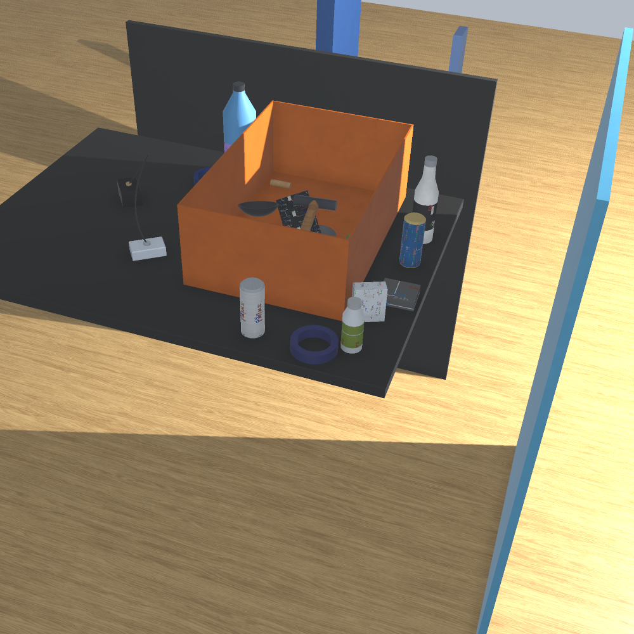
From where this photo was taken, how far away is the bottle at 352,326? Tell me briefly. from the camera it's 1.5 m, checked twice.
No need to estimate: it's 1.5 m.
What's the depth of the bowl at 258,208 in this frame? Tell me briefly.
The depth is 1.85 m.
